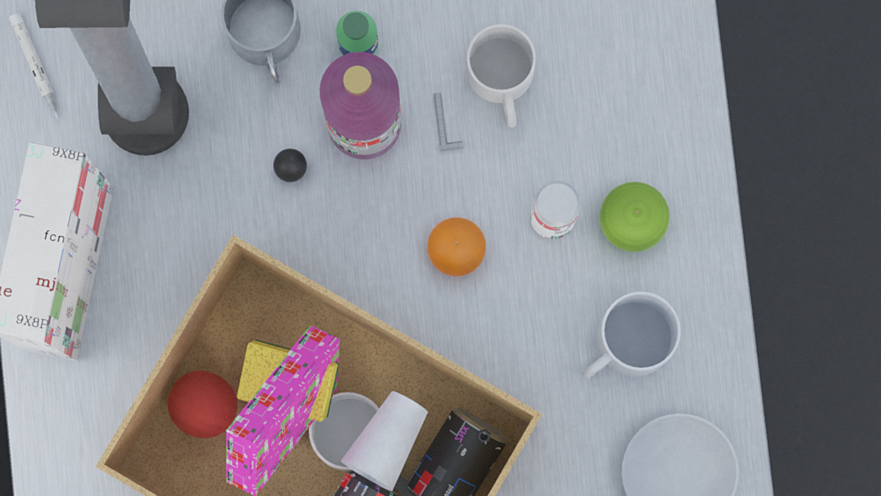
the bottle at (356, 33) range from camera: 3.4 m
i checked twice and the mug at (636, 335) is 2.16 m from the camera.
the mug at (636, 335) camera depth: 2.16 m
